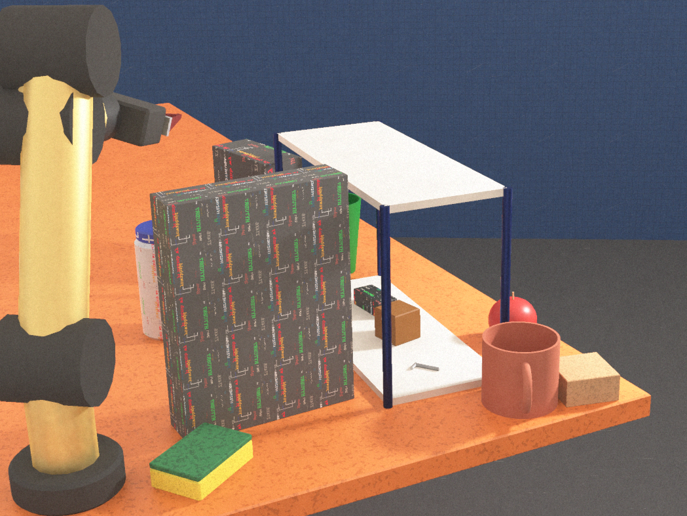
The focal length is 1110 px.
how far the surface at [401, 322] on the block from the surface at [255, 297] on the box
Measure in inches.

10.8 inches

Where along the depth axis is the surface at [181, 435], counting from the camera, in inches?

48.7 inches

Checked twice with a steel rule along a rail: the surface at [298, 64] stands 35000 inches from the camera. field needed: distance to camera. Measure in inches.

Roughly 176.5 inches. The 35000 inches figure must have the wrong number or unit.

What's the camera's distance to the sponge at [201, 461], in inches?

44.6 inches

